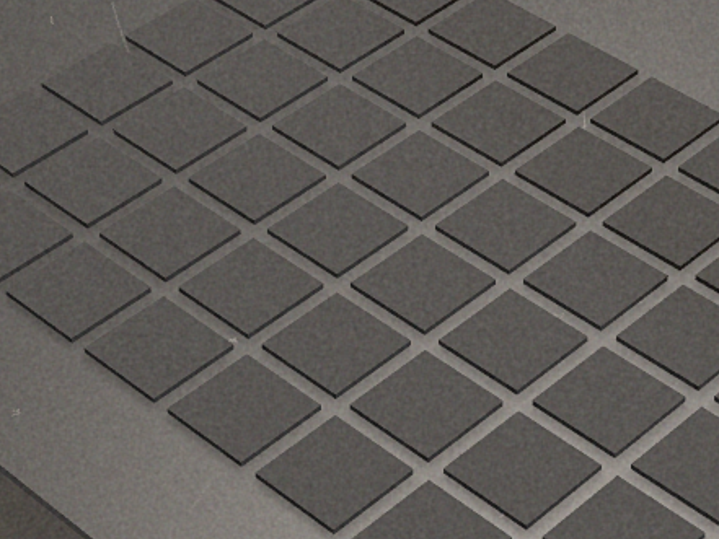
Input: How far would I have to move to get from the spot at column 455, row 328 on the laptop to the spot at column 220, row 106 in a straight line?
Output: 7 cm.
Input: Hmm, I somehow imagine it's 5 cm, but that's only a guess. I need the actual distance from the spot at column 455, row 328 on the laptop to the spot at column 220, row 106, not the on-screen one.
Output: 7 cm.
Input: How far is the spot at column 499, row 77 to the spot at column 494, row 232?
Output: 4.2 cm.
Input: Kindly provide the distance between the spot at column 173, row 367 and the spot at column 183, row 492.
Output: 2.5 cm.
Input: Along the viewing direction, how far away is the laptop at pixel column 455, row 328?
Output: 36.8 cm.
